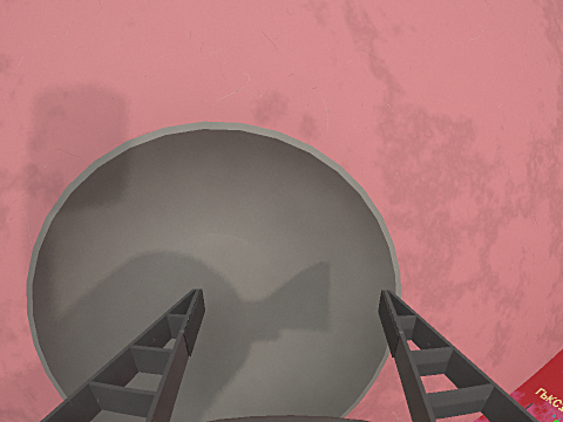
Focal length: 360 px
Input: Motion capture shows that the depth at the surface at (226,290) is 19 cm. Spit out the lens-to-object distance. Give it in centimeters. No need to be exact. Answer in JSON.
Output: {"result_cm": 19}
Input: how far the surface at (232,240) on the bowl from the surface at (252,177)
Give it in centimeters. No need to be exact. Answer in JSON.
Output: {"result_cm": 4}
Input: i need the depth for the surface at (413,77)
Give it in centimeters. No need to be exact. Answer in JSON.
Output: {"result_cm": 20}
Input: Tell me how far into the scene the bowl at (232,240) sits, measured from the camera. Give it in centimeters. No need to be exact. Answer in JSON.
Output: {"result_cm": 19}
